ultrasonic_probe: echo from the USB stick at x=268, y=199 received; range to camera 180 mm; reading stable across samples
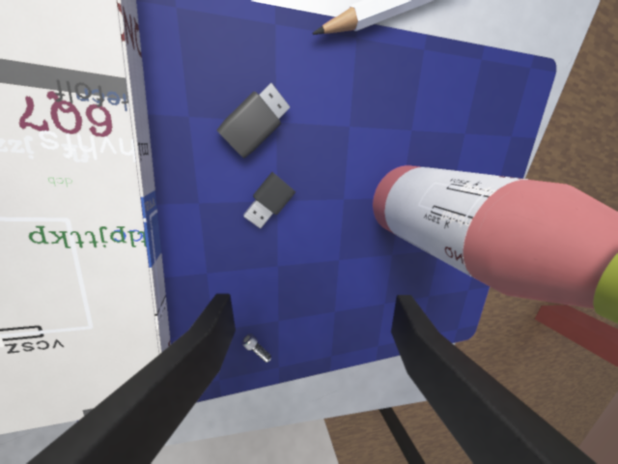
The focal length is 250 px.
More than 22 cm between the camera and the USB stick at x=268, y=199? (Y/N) N
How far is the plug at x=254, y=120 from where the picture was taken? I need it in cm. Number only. 15.9
